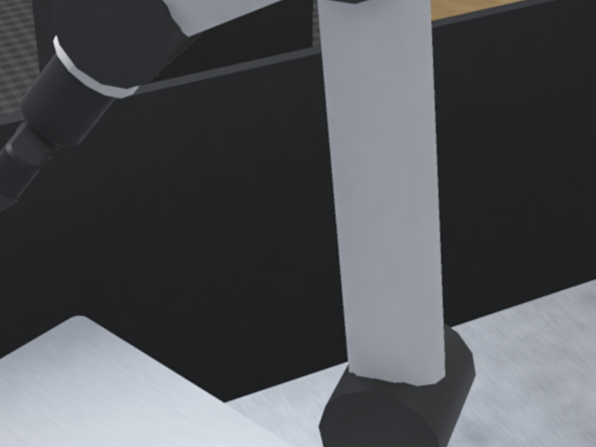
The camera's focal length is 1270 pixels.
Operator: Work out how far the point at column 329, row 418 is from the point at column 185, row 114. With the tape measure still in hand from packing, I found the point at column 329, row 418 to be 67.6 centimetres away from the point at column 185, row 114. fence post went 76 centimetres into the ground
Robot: 67.6 centimetres
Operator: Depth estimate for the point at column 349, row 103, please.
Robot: 93.1 centimetres
